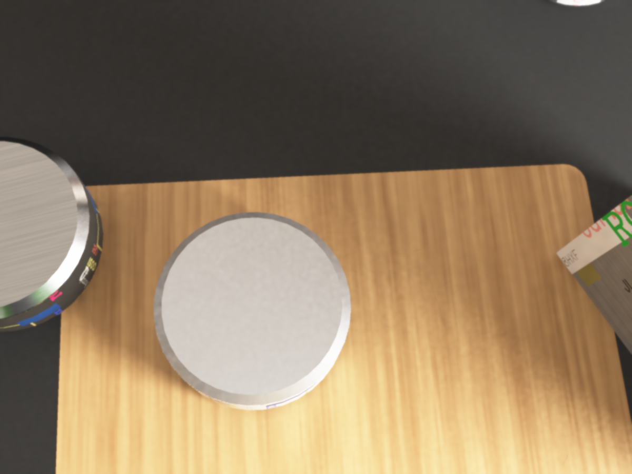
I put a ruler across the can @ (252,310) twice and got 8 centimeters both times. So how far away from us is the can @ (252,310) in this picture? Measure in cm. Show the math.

Physical size = 8.0 cm (given)
Edges: (164, 266), (338, 353)
Size in pixels = √((338 − 164)² + (353 − 266)²) = 195 px
Focal length ≈ 730 px
Depth = focal length × physical size ÷ size in pixels = 730 × 8.0 ÷ 195 = 29.9 cm
